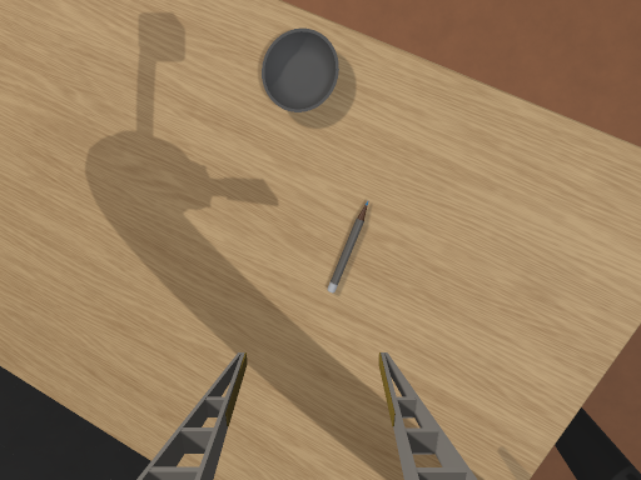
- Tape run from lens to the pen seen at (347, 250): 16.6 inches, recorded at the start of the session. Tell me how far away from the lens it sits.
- 16.6 inches.
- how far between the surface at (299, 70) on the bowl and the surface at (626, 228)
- 15.5 inches.
